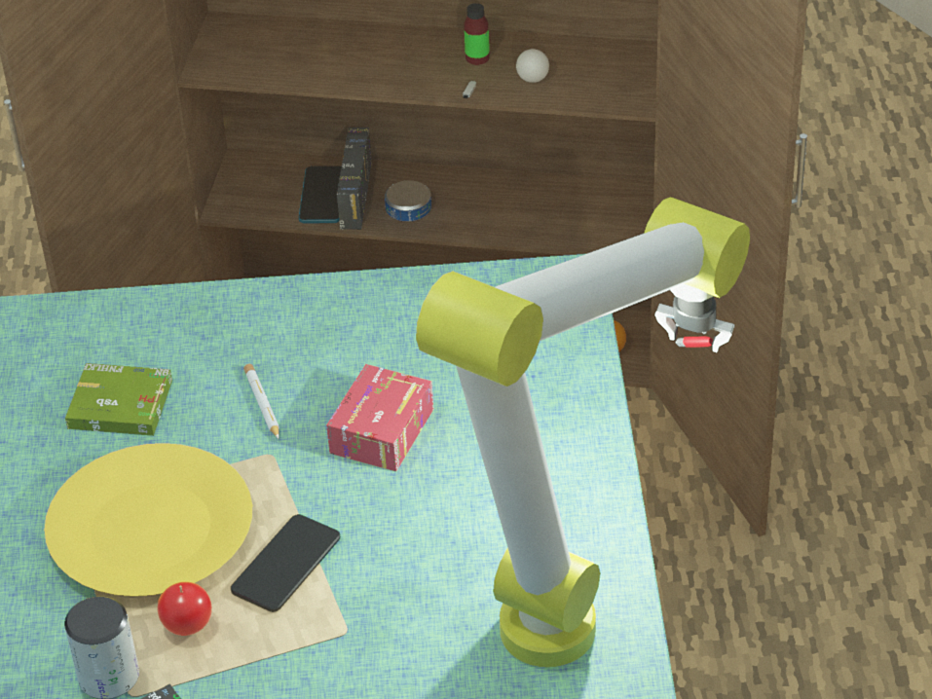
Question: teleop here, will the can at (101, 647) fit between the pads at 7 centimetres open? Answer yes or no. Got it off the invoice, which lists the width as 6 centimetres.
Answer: yes

